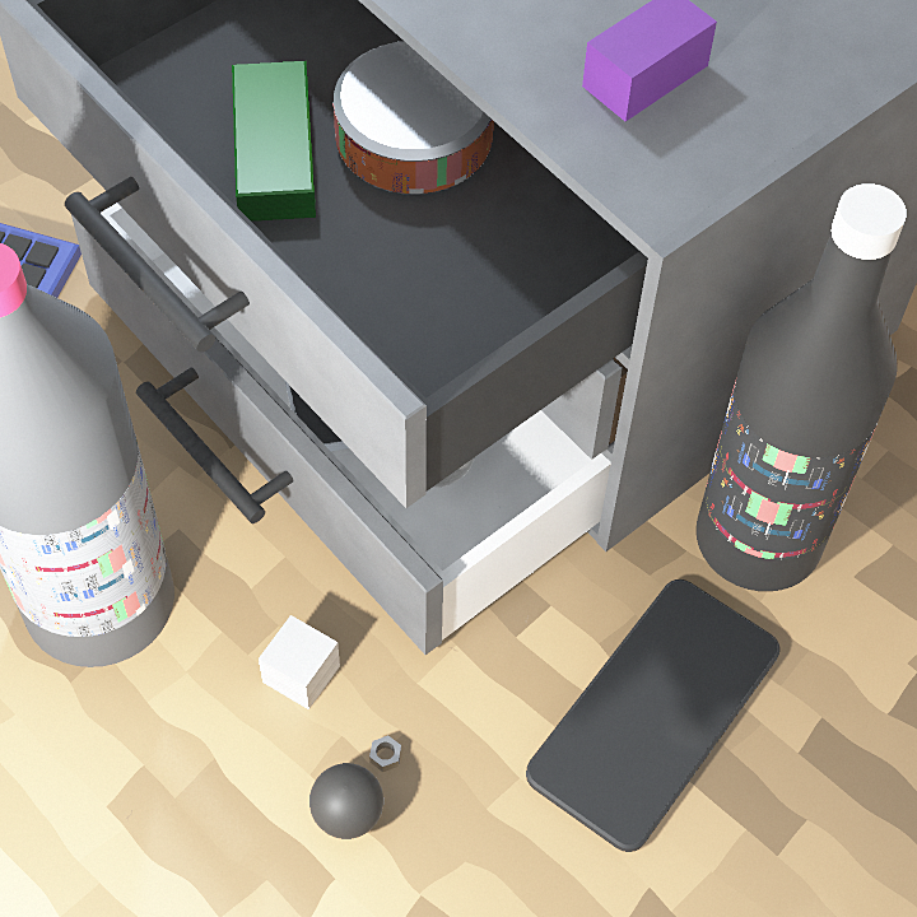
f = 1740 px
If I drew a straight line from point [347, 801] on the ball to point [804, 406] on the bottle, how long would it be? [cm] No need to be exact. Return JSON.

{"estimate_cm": 31}

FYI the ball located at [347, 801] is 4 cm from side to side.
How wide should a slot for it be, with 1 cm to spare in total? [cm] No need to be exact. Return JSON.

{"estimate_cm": 5}

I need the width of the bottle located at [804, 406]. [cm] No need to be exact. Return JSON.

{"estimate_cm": 8}

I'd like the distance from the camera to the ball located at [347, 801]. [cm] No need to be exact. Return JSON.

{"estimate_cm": 95}

